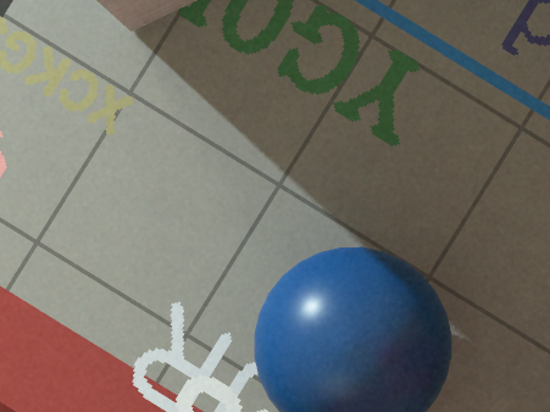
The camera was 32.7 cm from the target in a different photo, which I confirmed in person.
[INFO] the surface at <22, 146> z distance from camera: 56.1 cm
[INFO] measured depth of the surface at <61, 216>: 56 cm
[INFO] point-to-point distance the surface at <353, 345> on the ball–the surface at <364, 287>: 1.2 cm
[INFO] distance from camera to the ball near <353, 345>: 51.4 cm
